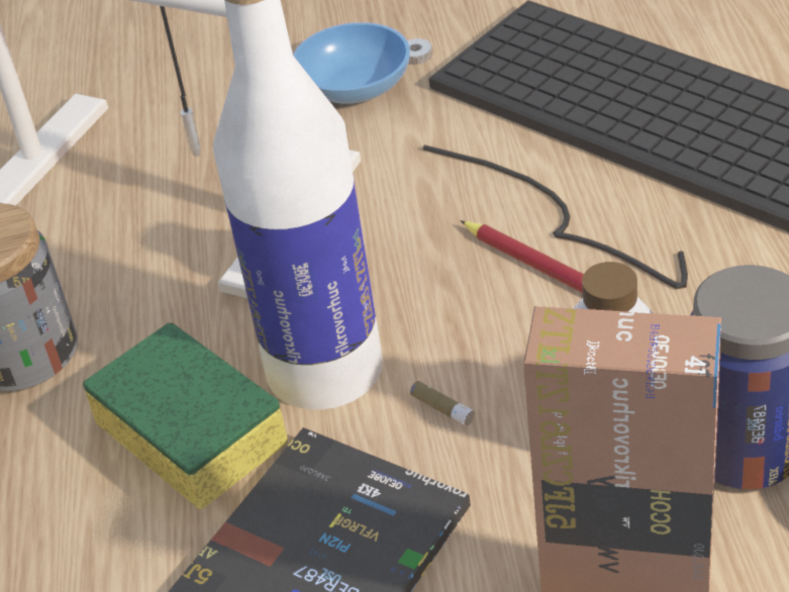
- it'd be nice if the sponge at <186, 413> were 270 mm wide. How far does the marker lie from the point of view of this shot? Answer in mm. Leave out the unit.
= 1034
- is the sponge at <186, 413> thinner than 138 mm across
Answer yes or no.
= yes
